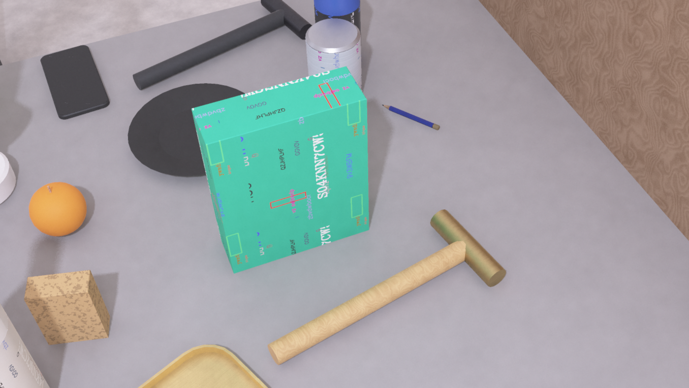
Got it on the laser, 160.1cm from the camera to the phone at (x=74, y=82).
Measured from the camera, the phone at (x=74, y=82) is 160.1cm away.
